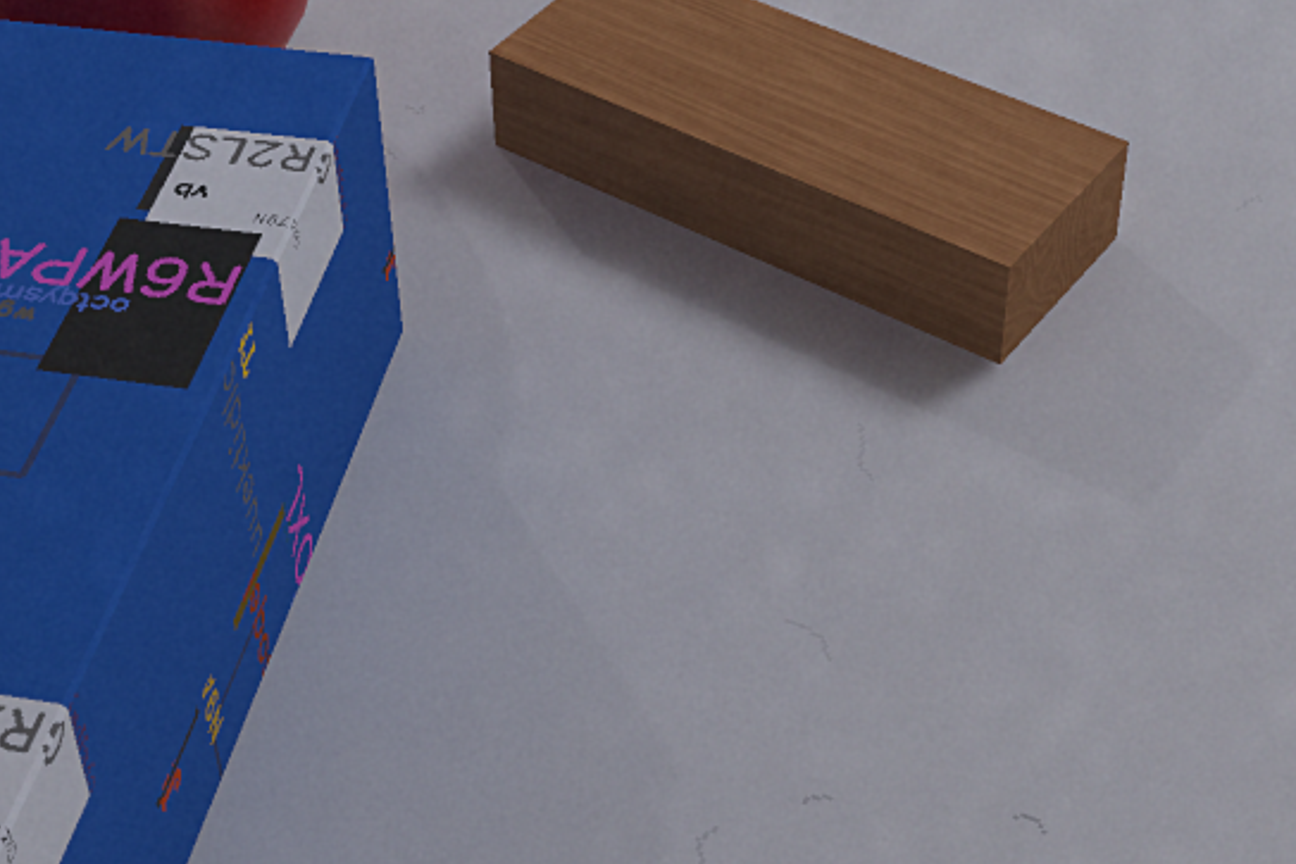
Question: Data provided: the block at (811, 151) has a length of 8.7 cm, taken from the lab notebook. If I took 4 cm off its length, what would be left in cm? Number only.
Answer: 4.7

